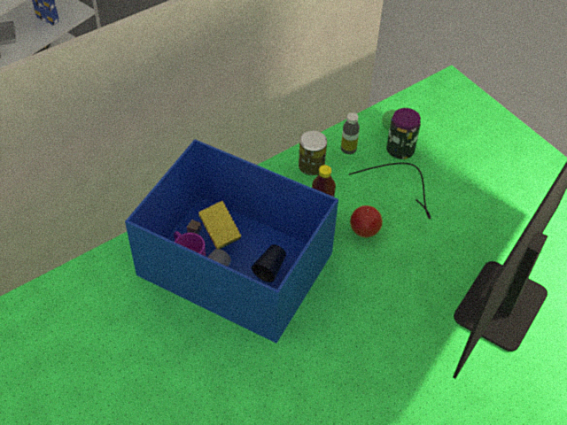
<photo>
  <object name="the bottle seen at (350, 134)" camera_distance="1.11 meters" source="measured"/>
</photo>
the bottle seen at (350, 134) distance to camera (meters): 1.11
